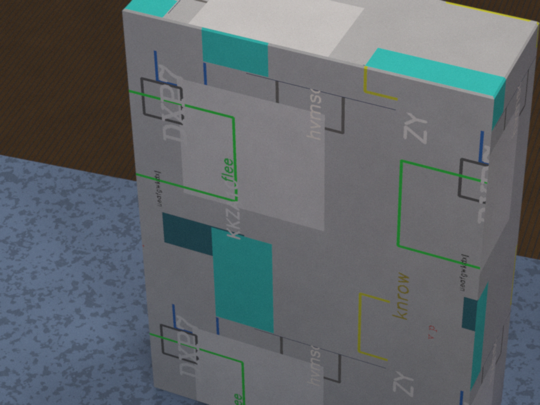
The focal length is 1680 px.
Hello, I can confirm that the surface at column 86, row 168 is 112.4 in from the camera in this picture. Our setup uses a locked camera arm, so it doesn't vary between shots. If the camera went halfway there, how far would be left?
That comes to 56.2 in.
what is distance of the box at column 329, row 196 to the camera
Depth: 36.1 in.
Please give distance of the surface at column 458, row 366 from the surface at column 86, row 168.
It comes to 77 in.
